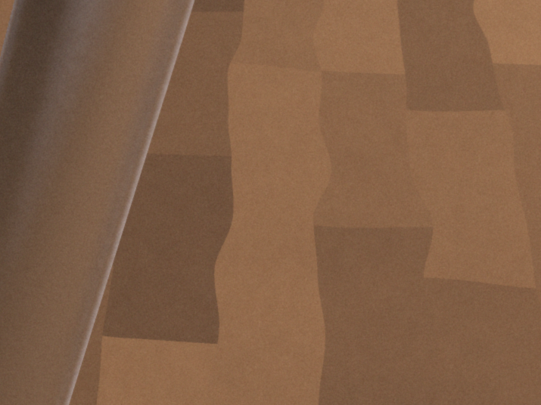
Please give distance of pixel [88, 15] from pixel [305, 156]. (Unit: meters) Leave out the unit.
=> 0.58
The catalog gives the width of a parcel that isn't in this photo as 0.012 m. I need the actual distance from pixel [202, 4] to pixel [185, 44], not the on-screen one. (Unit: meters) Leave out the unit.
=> 0.058
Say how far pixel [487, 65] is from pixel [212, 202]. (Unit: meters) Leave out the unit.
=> 0.245
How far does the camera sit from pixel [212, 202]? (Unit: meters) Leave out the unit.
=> 0.977
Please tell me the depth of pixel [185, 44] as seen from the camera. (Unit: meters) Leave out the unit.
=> 1.133
